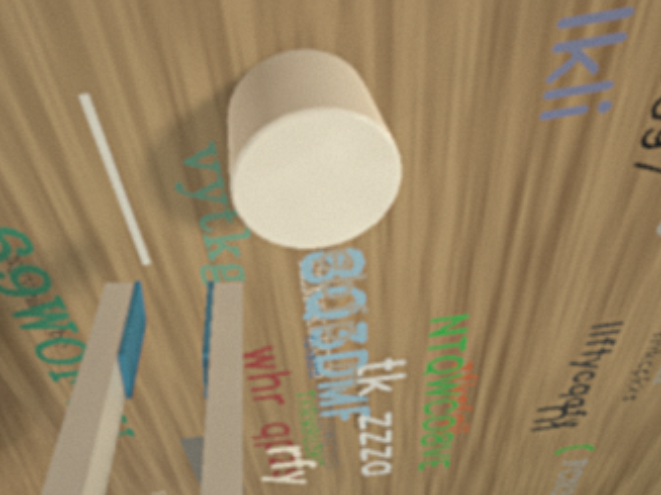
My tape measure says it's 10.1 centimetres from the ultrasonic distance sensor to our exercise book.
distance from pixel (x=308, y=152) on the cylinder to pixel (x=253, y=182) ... 1.6 centimetres.
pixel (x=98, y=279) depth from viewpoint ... 19.7 centimetres.
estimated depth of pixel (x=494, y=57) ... 16.5 centimetres.
